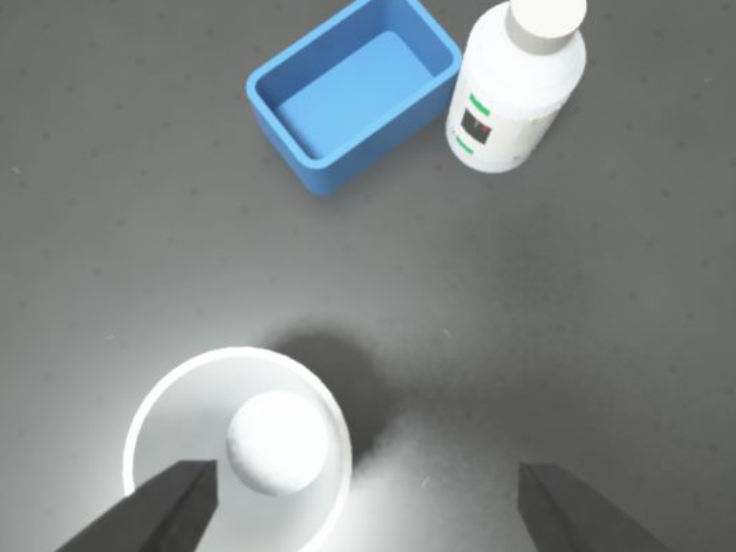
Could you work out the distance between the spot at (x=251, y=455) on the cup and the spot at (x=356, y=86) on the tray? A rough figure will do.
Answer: ~9 in
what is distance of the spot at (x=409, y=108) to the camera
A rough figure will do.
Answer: ~12 in
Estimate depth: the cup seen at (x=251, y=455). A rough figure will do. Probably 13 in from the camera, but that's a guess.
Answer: ~12 in
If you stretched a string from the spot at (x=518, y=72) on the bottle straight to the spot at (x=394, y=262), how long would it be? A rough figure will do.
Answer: ~5 in
